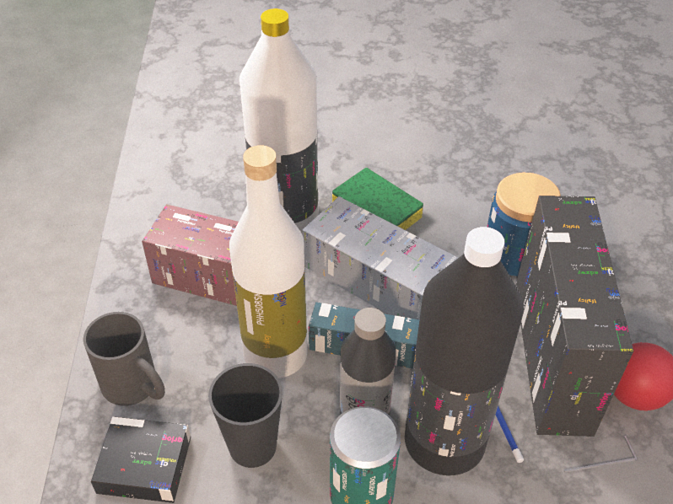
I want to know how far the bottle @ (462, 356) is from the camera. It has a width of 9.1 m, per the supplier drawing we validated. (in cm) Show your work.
9.1 m can't be right, so I'll go by the picture.
Physical size ≈ 8.3 cm
Endpoints: (417, 344), (510, 357)
Apparent size = √((510 − 417)² + (357 − 344)²) = 94 px
Focal length ≈ 840 px
Distance from the camera = focal length × physical size / apparent size = 840 × 8.3 / 94 = 74.2 cm
